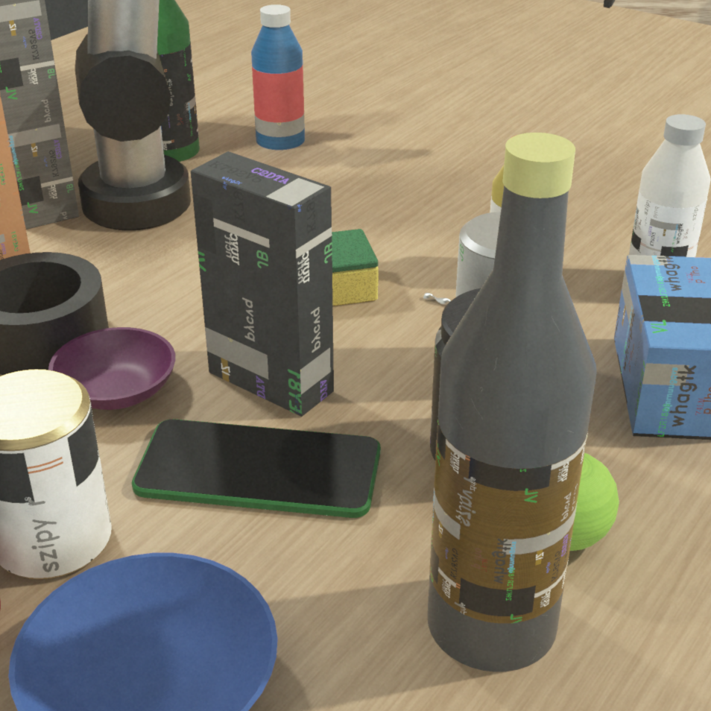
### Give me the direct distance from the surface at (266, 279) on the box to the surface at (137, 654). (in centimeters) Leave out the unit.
26.5

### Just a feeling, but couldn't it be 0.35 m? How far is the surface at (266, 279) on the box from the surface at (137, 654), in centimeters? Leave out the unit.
26.5

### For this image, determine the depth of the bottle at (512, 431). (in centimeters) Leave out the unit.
53.2

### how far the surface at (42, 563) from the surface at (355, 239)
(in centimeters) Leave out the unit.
40.2

